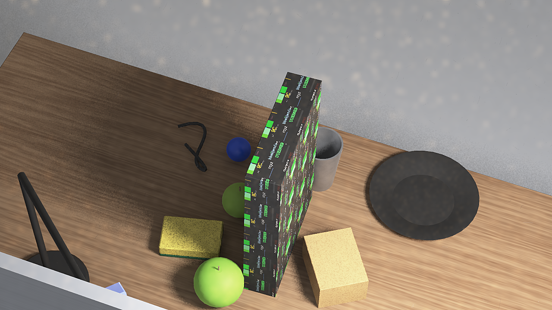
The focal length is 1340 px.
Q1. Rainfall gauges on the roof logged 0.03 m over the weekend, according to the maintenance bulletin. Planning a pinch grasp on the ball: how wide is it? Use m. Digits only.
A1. 0.04

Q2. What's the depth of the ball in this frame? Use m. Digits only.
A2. 2.29

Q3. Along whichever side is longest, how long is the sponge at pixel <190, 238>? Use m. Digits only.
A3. 0.1

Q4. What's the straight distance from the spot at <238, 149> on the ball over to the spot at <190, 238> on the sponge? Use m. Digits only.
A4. 0.19

